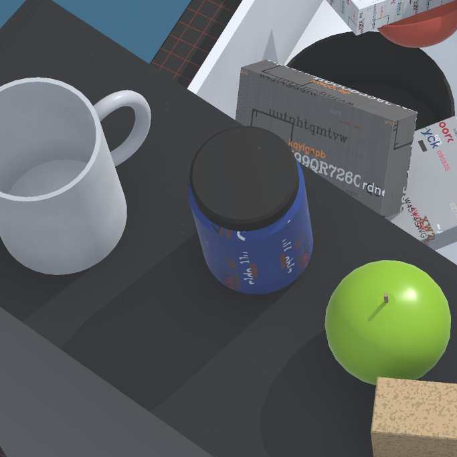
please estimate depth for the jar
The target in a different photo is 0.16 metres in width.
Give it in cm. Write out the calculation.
Actual size ≈ 7.0 cm
Endpoints: (194, 218), (307, 201)
Apparent size = √((307 − 194)² + (218 − 201)²) = 114 px
Focal length ≈ 2160 px
Depth = focal length × actual size / apparent size = 2160 × 7.0 / 114 = 132.6 cm
